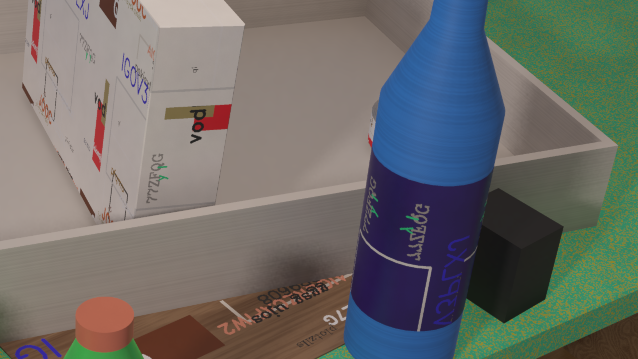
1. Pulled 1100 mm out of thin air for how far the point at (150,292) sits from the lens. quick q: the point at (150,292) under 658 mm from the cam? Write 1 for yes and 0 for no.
0
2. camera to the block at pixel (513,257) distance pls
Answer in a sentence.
The block at pixel (513,257) is at a depth of 866 mm.
